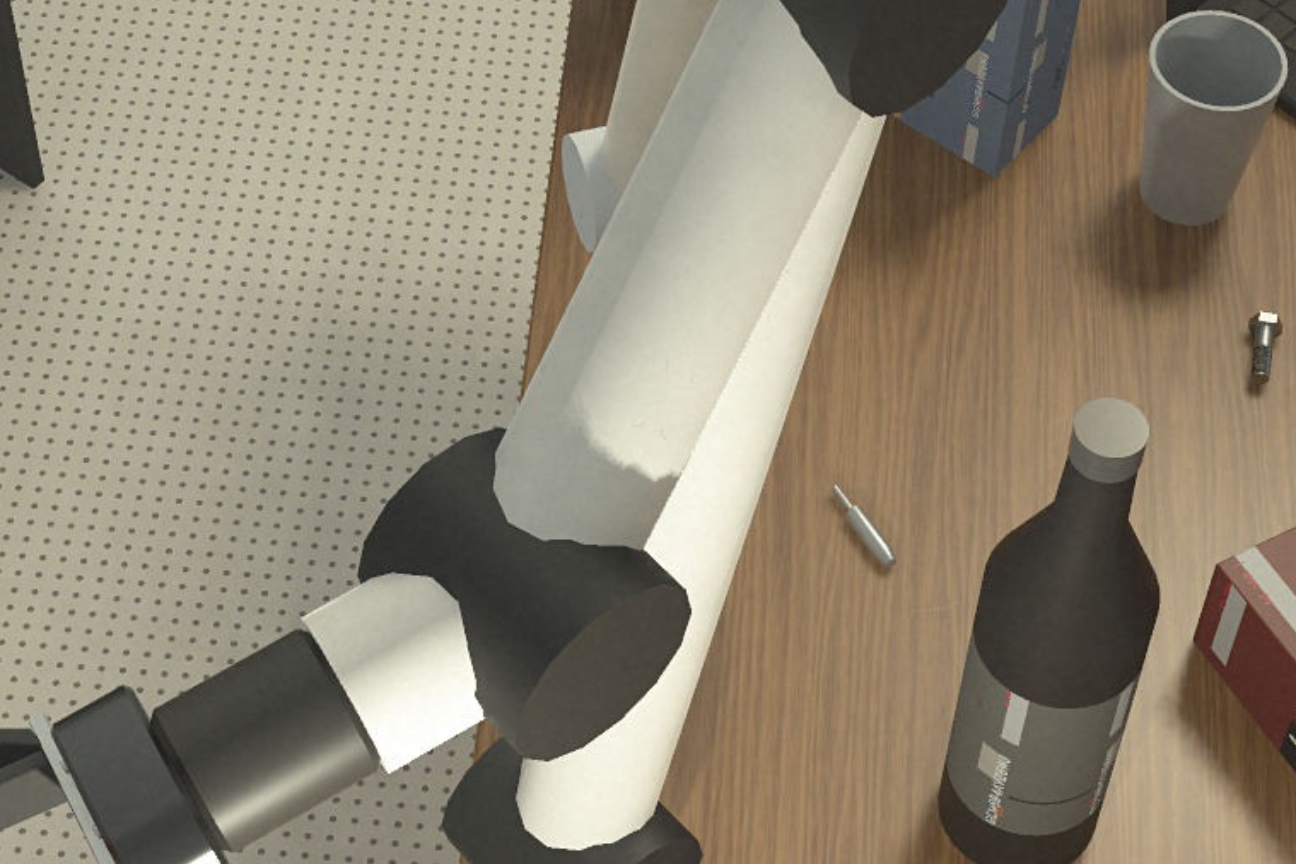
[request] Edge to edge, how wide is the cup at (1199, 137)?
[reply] 0.06m
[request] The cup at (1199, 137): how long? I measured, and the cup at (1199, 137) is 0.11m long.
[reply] 0.11m
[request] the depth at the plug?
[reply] 1.5m
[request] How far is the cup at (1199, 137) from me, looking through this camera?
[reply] 1.57m
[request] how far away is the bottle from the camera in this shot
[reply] 1.26m
